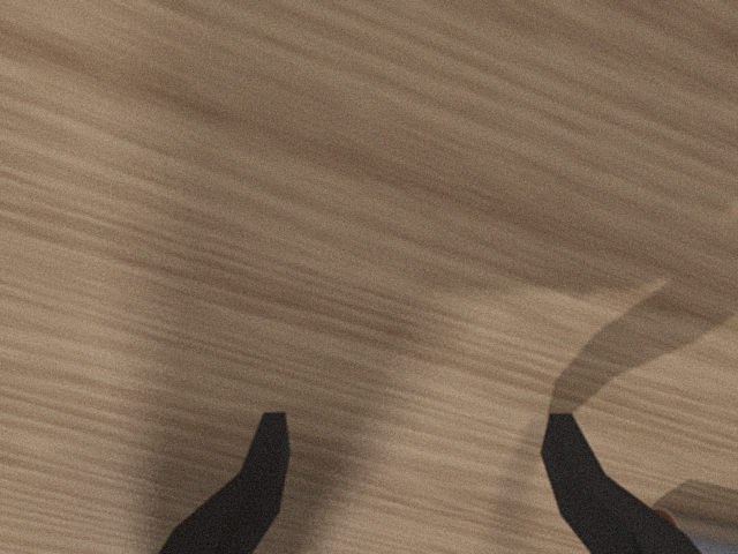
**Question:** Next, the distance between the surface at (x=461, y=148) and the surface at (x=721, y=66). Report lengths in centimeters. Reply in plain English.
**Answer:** 5 cm or so.

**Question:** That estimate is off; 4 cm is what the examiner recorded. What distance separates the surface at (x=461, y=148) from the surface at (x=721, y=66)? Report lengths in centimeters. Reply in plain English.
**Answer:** It comes to 4 cm.

